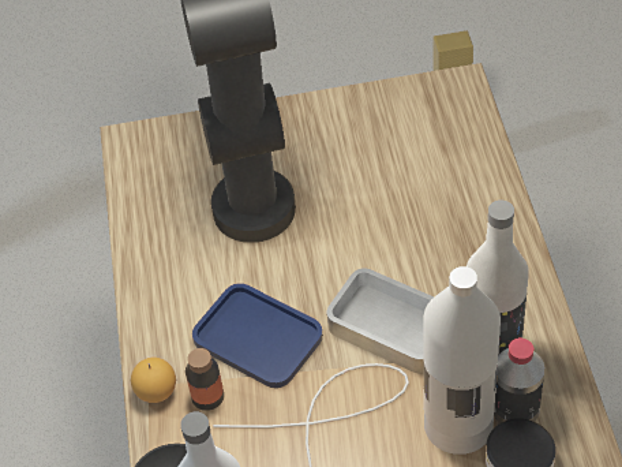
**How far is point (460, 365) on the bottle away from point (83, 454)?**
Straight line: 1.4 m.

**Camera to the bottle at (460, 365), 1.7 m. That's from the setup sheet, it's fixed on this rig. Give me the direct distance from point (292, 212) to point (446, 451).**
It comes to 0.5 m.

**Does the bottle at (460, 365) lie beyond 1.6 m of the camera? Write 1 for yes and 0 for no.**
1

